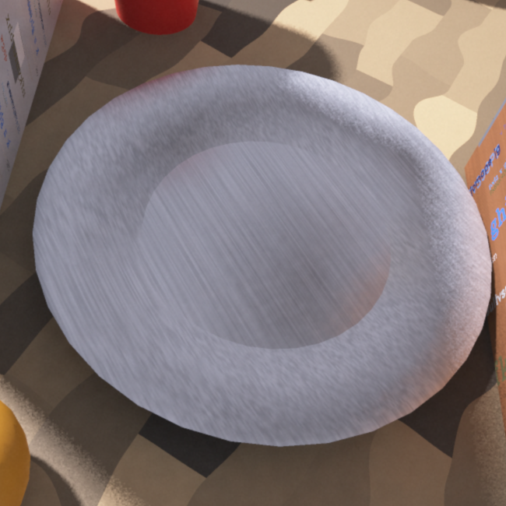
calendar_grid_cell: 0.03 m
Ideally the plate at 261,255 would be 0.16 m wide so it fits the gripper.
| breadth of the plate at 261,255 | 0.21 m. |
